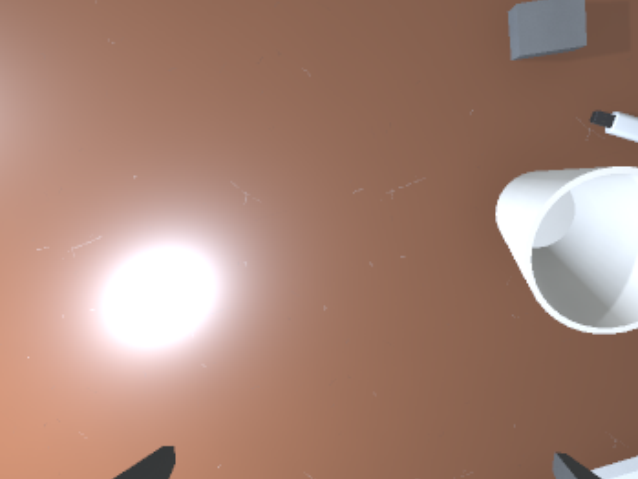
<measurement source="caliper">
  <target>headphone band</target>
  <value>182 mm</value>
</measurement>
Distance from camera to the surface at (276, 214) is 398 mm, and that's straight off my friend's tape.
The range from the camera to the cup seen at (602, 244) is 313 mm.
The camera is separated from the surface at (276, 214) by 398 mm.
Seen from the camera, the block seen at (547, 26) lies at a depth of 313 mm.
